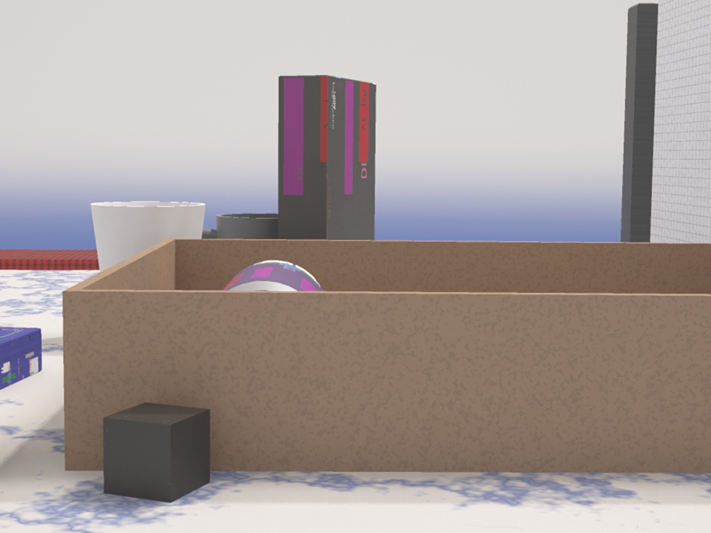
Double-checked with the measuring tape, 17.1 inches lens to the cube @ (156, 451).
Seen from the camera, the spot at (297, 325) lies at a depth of 18.6 inches.
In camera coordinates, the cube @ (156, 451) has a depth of 17.1 inches.
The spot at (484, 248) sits 30.2 inches from the camera.
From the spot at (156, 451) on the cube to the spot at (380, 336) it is 4.1 inches.
